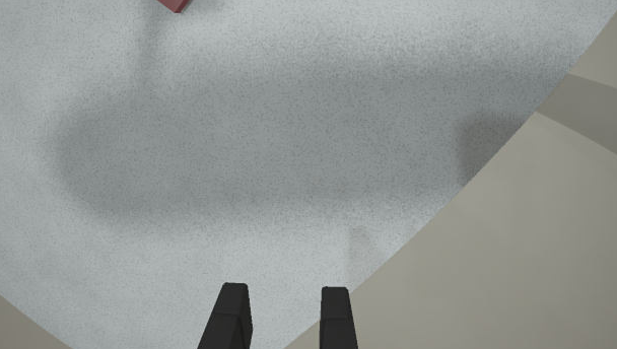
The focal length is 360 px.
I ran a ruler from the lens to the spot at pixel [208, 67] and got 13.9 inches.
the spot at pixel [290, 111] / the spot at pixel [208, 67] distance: 3.8 inches
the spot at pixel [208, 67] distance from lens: 13.9 inches
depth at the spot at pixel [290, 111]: 14.6 inches
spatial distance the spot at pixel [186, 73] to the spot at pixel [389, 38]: 8.2 inches
